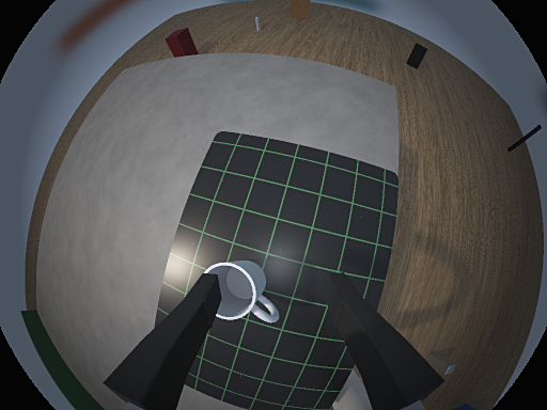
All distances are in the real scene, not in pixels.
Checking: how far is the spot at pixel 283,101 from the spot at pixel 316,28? 2461 millimetres
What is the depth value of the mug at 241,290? 265 millimetres
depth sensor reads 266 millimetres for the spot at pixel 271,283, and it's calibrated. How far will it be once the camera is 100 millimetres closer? 166 millimetres
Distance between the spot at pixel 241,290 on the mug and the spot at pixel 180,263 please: 119 millimetres
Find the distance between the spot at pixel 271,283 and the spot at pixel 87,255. 487 millimetres
